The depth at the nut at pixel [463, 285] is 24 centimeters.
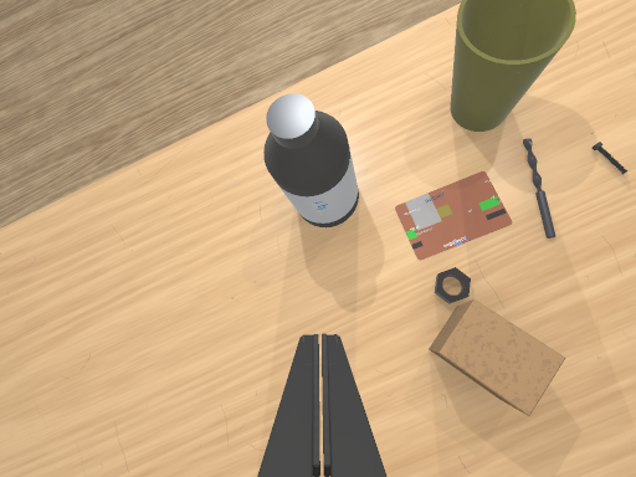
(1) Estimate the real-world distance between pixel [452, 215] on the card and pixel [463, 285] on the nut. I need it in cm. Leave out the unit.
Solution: 4.8
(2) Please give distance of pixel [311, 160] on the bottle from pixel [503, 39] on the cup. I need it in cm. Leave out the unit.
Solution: 15.1
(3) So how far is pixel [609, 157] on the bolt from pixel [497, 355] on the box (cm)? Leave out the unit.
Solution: 15.7
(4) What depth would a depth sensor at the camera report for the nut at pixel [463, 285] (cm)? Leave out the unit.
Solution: 24
